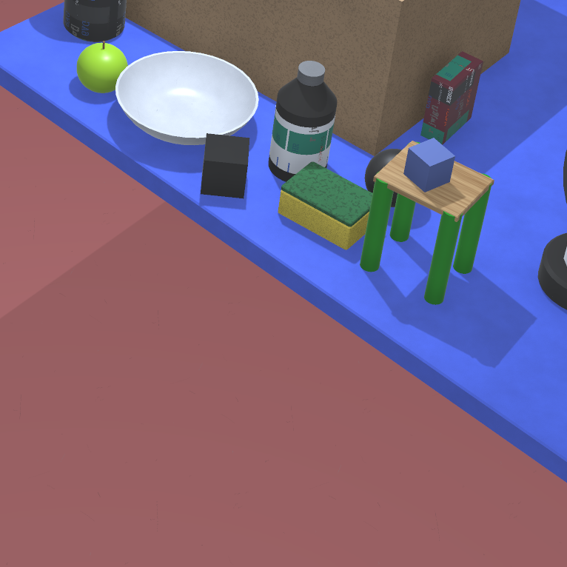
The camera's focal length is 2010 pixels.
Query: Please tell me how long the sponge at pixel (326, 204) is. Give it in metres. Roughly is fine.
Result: ~0.1 metres
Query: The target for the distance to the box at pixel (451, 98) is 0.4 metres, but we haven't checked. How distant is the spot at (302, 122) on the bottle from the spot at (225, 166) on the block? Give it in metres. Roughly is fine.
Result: ~0.1 metres
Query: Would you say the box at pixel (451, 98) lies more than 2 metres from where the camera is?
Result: Yes
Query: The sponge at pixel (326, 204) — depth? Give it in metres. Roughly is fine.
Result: ~2.2 metres
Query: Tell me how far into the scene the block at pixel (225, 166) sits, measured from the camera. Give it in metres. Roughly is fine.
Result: ~2.2 metres
